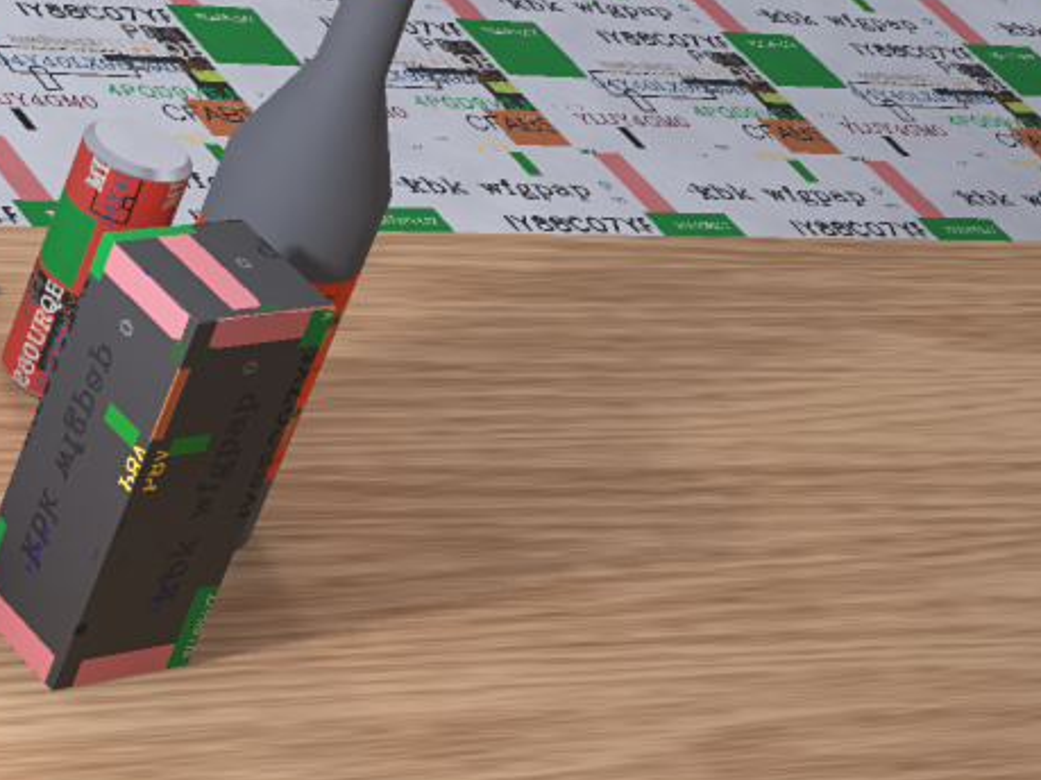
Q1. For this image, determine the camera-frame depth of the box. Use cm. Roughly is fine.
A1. 166 cm

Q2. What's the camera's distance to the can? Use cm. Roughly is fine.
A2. 187 cm

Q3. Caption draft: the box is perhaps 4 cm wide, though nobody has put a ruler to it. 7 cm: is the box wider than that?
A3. yes

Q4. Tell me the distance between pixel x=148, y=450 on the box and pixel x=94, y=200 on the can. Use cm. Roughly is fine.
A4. 23 cm

